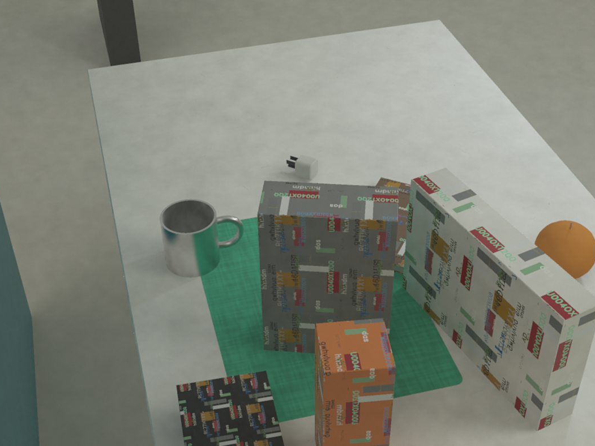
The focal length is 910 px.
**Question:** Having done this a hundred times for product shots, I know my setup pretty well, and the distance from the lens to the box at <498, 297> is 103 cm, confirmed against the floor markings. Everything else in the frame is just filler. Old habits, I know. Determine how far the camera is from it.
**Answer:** 103 cm.

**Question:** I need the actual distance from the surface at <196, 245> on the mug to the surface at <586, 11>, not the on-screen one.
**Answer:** 243.5 cm.

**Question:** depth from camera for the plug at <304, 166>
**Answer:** 141.2 cm.

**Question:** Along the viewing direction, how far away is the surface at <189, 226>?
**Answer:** 129.4 cm.

